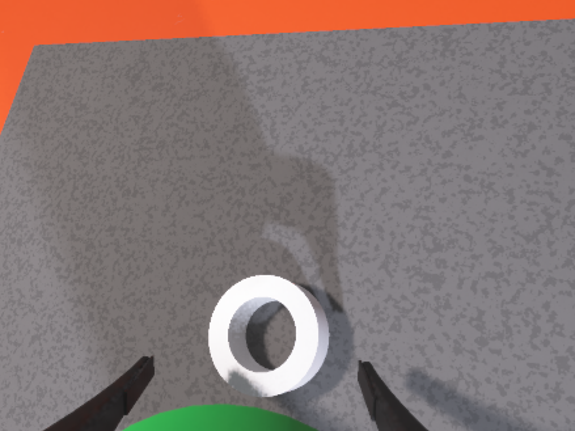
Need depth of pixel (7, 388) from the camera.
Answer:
23.6 centimetres
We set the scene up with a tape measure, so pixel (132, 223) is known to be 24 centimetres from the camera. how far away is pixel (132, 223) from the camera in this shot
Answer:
24 centimetres
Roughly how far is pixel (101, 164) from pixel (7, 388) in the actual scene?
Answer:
14.3 centimetres
